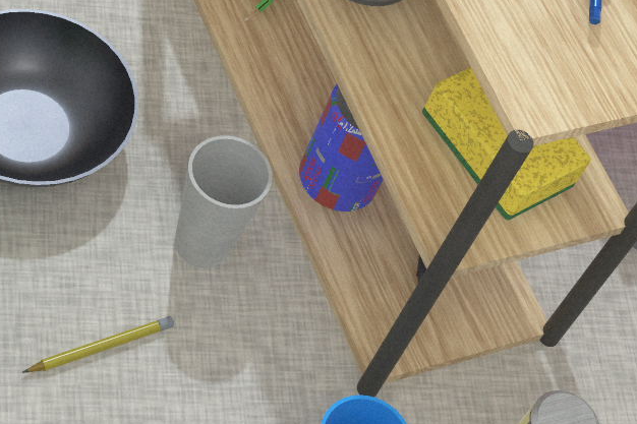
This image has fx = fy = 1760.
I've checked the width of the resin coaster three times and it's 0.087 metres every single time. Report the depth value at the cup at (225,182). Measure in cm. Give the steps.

True size ≈ 6.0 cm
Edge pixels: (182, 195), (256, 209)
Size in pixels = √((256 − 182)² + (209 − 195)²) = 75 px
Depth = focal length × true size ÷ size in pixels = 1760 × 6.0 ÷ 75 = 140.8 cm
